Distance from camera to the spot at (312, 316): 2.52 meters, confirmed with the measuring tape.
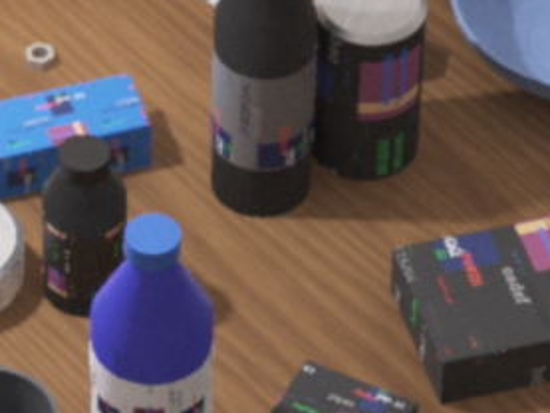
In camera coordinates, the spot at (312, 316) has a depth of 2.52 meters.
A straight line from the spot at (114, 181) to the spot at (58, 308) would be 0.09 meters long.
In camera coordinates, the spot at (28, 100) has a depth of 2.58 meters.
